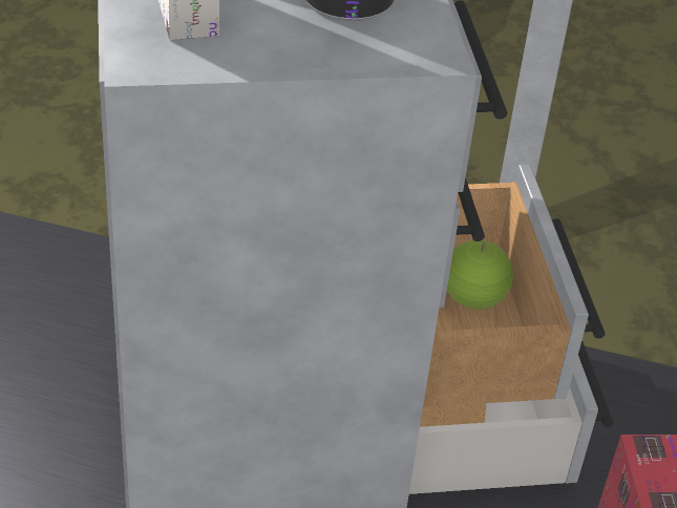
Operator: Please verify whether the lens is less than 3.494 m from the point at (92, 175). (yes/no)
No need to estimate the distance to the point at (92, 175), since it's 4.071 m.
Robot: No.
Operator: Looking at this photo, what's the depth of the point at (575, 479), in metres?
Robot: 1.878
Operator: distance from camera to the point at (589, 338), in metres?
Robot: 3.706
